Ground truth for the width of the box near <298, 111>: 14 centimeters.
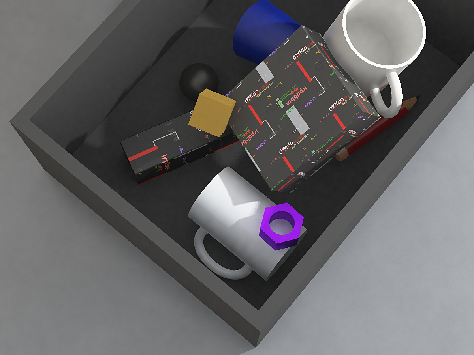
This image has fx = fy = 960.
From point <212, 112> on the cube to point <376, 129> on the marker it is 23.3 centimeters.
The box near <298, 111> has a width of 14 centimeters.
